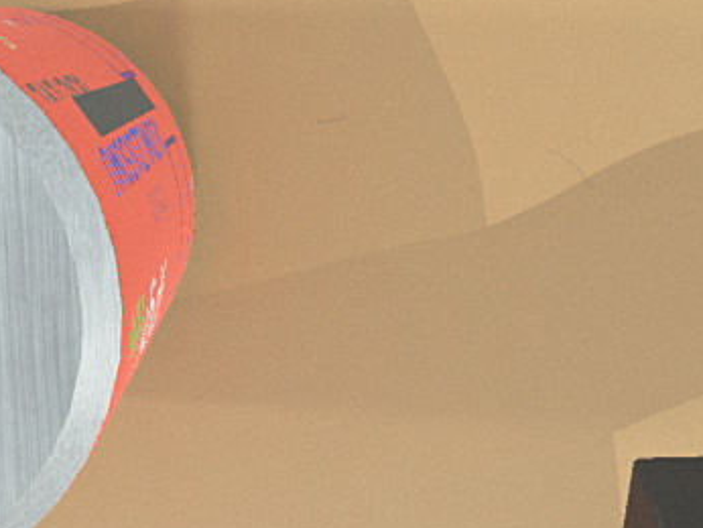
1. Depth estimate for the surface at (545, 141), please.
0.272 meters
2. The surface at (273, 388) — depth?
0.278 meters
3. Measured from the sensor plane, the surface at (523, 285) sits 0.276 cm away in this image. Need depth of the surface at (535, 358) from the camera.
0.278 meters
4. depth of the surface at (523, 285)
I think there's been a mix-up: it looks like 0.276 meters, not 0.276 cm.
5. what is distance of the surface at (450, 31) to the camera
0.268 meters
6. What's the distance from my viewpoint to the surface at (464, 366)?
0.278 meters
